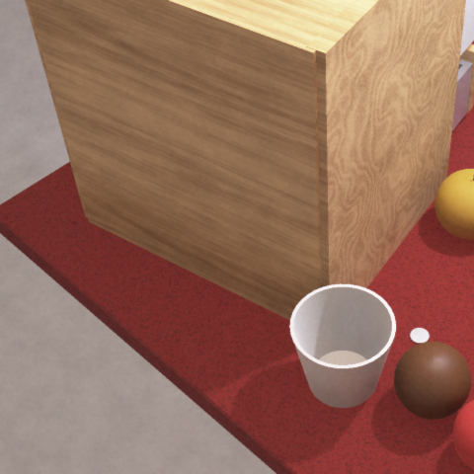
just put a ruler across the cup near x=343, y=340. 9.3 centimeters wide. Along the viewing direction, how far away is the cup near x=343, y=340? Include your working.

Real span = 9.3 cm (from the question)
Edge pixels: (300, 360), (395, 326)
Apparent span = sqrt((395 - 300)**2 + (360 - 326)**2) = 101 px
Focal length ~ 970 px
Depth = focal length * real span / apparent span = 970 * 9.3 / 101 = 89.3 cm
